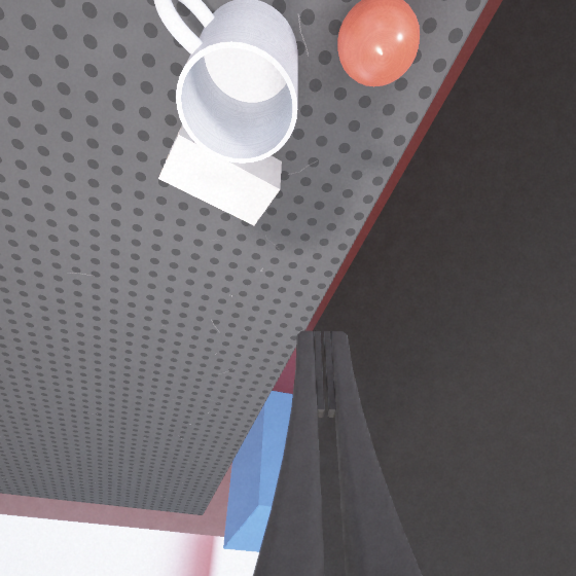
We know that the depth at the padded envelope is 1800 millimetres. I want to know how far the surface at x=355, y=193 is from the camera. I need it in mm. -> 425 millimetres
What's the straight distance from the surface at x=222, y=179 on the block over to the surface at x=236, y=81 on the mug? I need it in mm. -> 78 millimetres
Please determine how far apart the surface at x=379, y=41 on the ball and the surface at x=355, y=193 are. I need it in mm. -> 163 millimetres
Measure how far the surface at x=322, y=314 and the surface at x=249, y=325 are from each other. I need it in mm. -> 1124 millimetres
